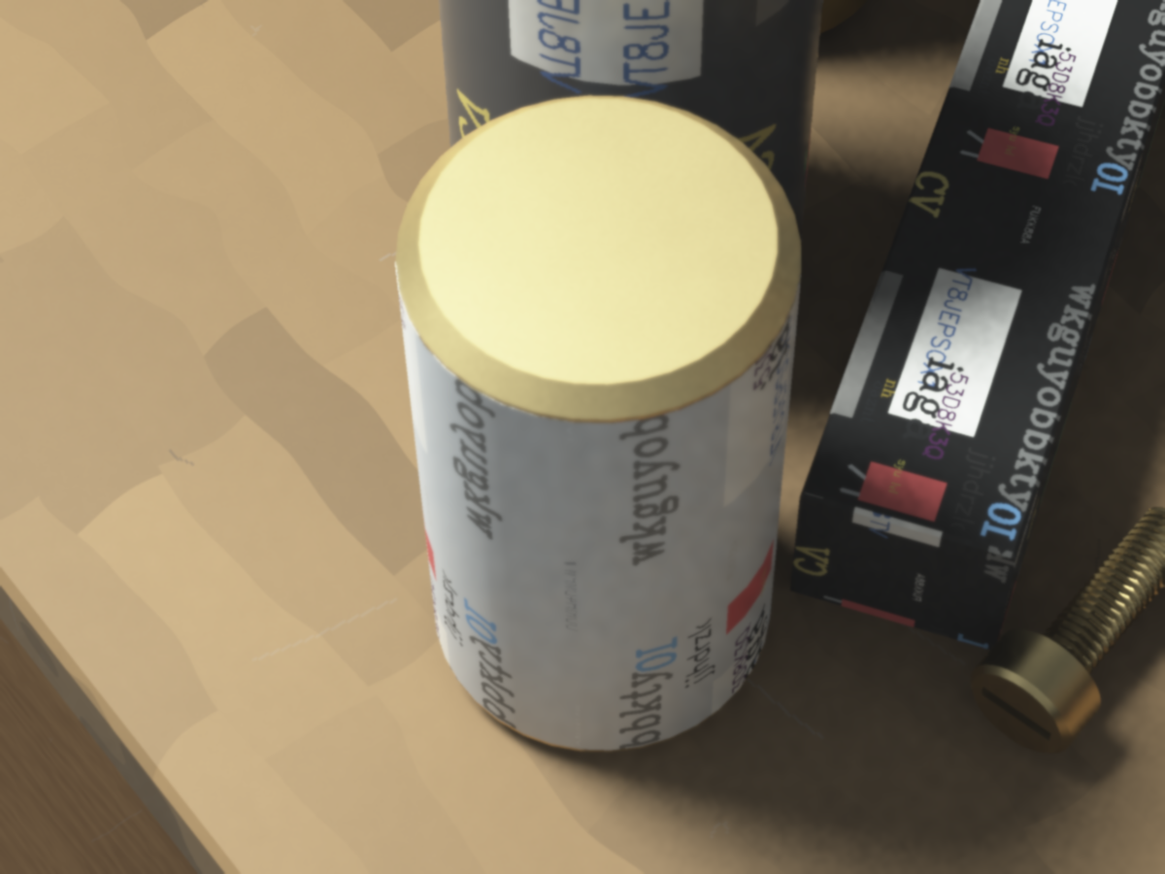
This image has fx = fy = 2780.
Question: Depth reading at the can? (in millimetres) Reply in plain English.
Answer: About 435 mm.

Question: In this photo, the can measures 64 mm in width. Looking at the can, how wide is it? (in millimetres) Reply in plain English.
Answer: It's 64 mm, as stated.

